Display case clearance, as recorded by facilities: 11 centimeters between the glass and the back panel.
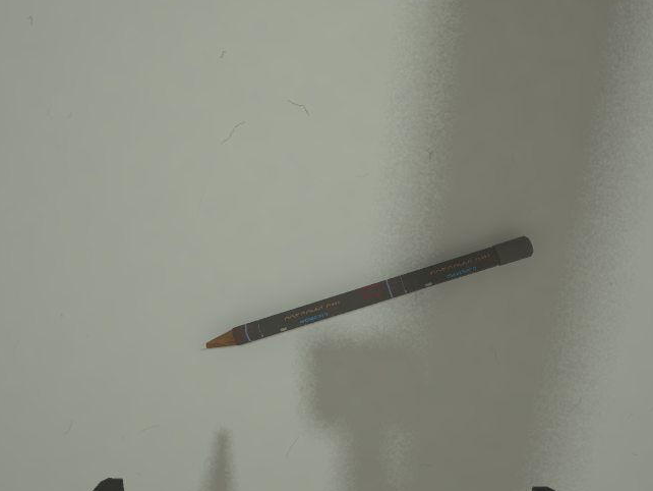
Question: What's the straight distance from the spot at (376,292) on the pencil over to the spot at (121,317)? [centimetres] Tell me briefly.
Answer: The spot at (376,292) on the pencil and the spot at (121,317) are 10.8 centimeters apart.

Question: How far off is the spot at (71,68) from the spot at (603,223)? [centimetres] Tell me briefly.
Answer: Between the spot at (603,223) and the spot at (71,68), the distance is 20.8 centimeters.

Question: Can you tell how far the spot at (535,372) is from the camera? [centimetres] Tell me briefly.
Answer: The z-distance from the camera to the spot at (535,372) is 22.1 centimeters.

